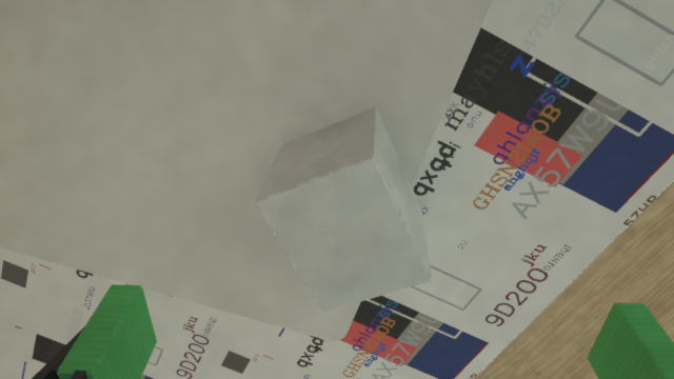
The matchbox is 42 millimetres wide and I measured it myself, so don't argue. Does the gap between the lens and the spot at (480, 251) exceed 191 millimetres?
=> Yes
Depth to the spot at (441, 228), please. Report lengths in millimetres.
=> 287
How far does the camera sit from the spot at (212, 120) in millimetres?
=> 264
